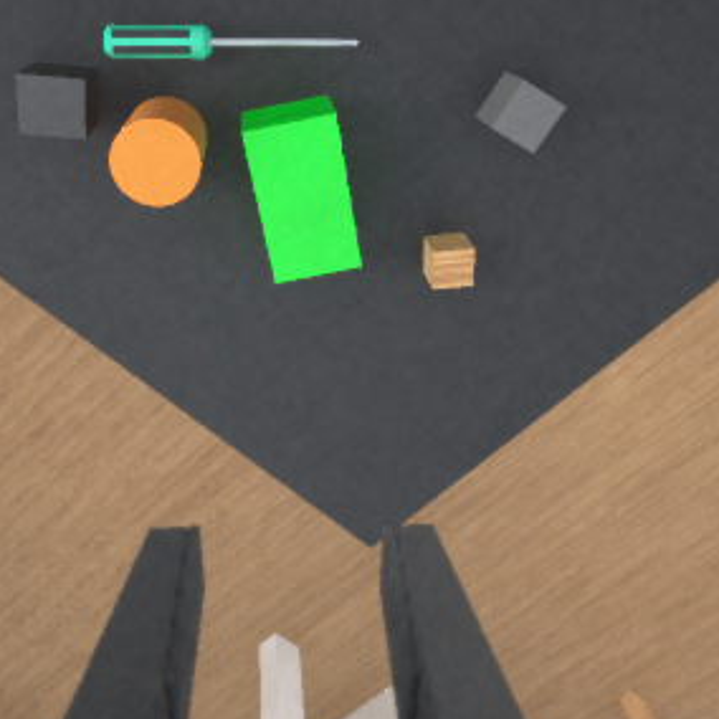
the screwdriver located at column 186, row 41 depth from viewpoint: 33 cm
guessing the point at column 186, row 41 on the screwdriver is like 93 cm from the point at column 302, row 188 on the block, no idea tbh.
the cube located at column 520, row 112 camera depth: 37 cm
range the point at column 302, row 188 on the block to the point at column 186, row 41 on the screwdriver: 10 cm
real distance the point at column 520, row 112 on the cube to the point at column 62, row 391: 130 cm
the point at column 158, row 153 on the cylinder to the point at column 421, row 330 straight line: 21 cm
